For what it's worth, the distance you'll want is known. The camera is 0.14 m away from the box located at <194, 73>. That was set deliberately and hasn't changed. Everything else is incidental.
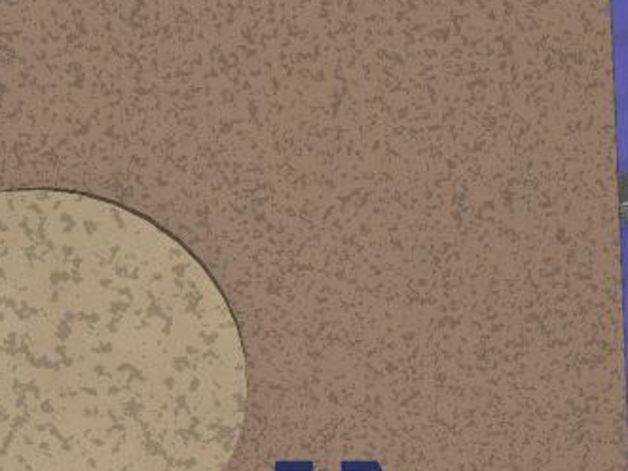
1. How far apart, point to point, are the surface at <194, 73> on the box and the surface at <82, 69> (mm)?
28 mm
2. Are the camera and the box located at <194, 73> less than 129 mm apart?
no
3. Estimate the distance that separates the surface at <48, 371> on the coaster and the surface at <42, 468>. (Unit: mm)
29 mm
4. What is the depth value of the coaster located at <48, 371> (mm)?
150 mm
